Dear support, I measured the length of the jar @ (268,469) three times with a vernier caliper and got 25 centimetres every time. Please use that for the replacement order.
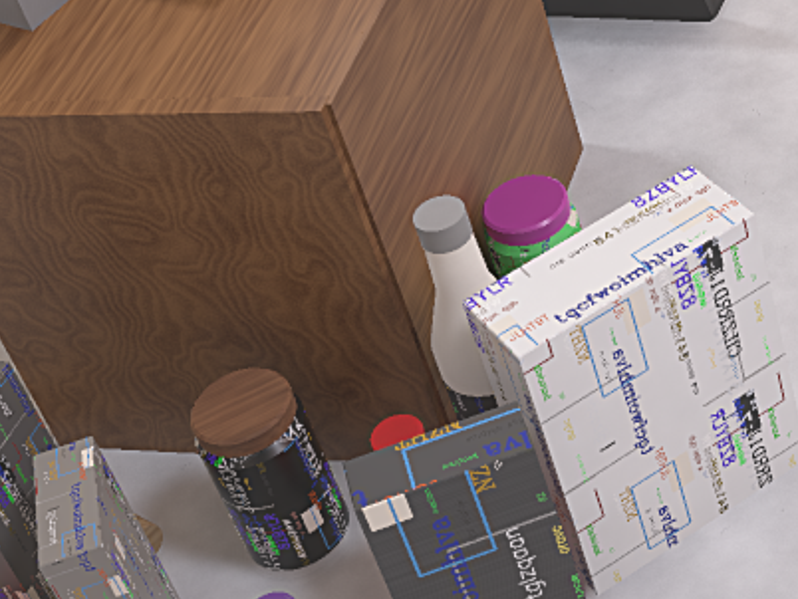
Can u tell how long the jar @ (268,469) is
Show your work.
Physical size = 25.0 cm (as stated)
There's nothing to calculate: the length is 25.0 cm.
